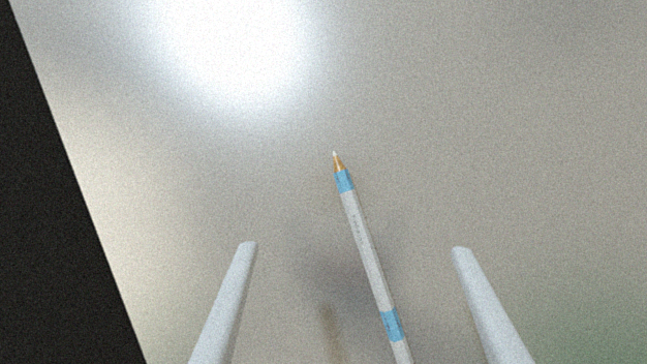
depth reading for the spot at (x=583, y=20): 7.2 inches
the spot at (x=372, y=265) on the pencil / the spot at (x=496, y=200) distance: 3.3 inches
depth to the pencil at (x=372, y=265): 7 inches
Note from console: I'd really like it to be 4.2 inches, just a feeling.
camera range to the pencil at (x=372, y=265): 7 inches
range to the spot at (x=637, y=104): 7.1 inches
